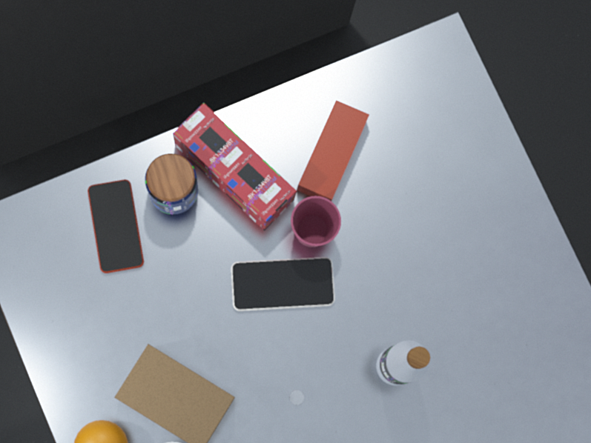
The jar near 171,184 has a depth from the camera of 171 centimetres.
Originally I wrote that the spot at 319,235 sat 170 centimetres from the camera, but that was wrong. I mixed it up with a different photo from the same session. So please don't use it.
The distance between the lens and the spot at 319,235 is 181 centimetres.
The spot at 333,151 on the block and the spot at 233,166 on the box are 16 centimetres apart.
